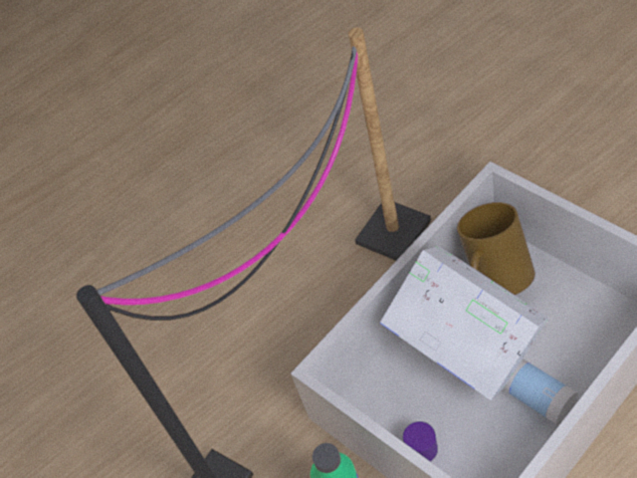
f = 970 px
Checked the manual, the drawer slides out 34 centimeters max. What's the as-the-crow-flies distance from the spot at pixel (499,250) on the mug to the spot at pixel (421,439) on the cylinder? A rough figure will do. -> 26 centimeters
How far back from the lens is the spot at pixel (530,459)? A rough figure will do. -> 117 centimeters
